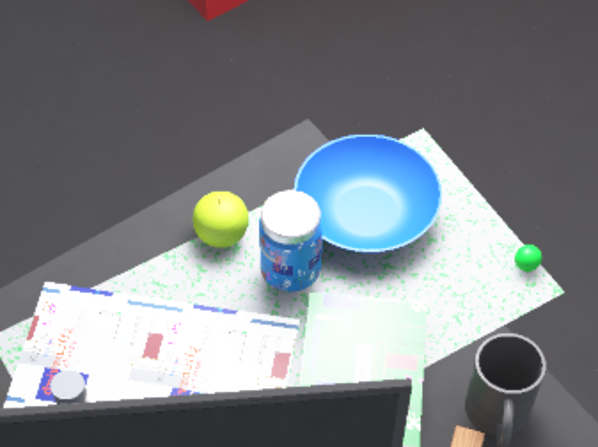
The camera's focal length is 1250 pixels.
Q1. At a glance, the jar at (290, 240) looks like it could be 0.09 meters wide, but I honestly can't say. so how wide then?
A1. about 0.07 meters

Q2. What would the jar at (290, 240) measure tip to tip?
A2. about 0.11 meters

